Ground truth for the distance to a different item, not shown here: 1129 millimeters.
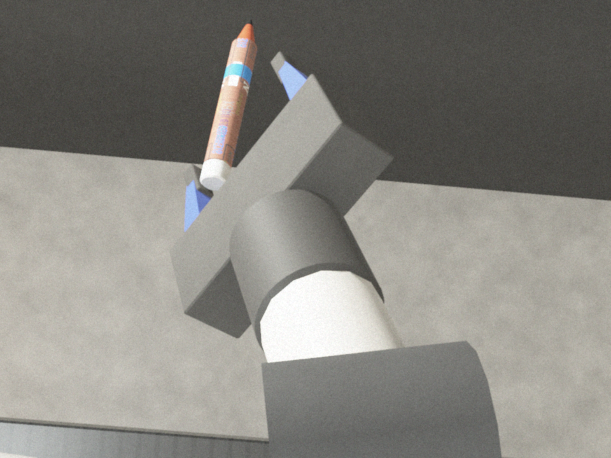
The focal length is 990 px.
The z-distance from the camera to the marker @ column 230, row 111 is 542 millimeters.
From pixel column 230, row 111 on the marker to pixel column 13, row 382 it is 1137 millimeters.
